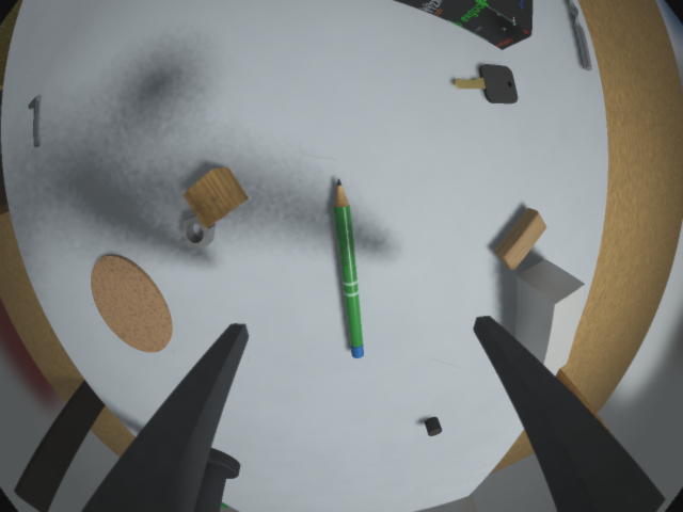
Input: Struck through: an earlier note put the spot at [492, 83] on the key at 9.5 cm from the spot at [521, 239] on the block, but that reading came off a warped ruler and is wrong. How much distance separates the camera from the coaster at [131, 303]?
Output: 15.9 cm.
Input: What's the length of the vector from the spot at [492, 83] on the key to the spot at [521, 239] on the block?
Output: 10.5 cm.
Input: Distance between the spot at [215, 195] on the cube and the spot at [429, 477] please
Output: 52.6 cm.
